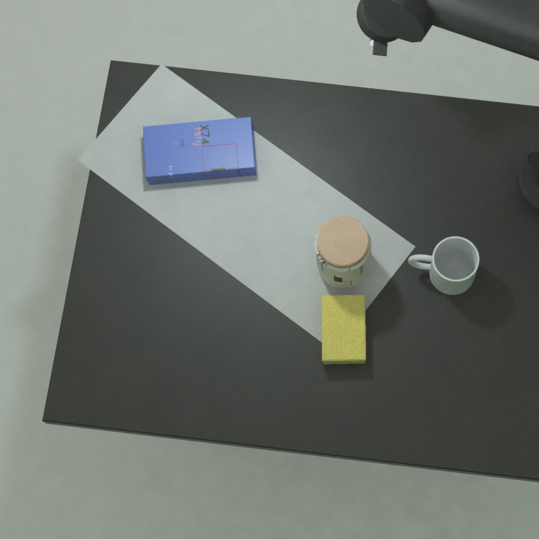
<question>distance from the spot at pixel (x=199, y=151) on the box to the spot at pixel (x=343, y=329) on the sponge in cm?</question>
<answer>38 cm.</answer>
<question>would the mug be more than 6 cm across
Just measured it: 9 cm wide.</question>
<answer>Yes.</answer>
